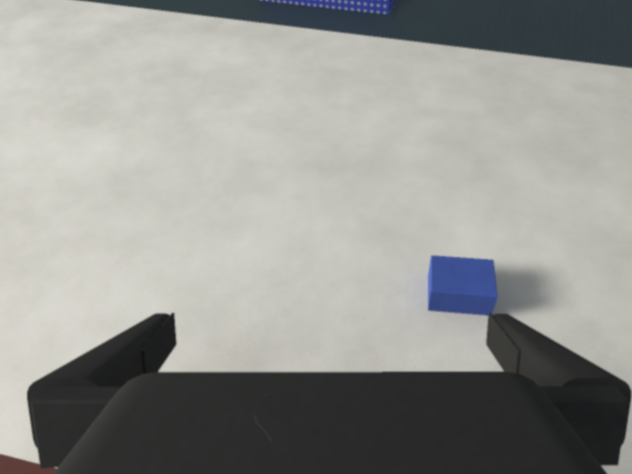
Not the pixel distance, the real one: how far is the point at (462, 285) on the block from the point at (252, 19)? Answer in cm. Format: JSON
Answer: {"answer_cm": 261.2}
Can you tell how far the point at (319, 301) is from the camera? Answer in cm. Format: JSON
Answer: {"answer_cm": 24.4}
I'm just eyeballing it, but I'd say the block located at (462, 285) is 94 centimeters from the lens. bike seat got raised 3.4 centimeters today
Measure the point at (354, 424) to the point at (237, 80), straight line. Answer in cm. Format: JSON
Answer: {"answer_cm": 35}
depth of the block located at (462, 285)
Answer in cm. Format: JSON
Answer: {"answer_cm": 22.6}
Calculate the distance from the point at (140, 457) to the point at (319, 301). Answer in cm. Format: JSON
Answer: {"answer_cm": 17.1}
